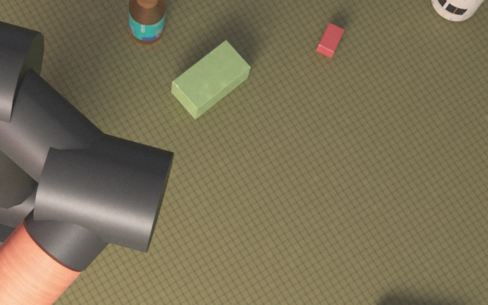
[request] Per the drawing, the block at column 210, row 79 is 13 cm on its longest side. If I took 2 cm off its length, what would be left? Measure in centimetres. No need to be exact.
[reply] 11
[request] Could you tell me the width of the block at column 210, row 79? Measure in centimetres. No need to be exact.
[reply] 8
